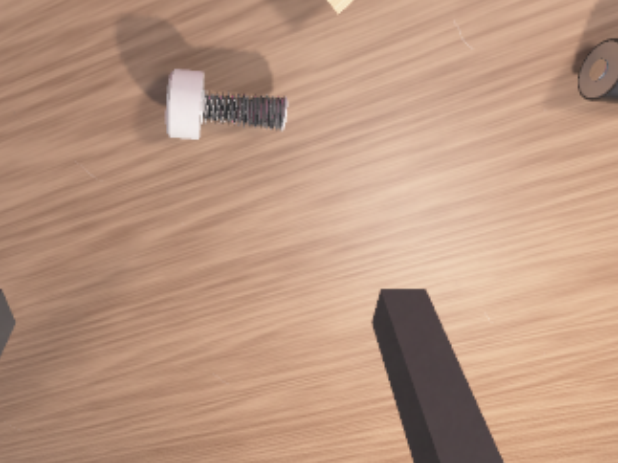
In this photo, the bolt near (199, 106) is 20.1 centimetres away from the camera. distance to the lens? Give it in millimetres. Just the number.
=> 201
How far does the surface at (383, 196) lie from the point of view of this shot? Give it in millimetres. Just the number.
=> 277
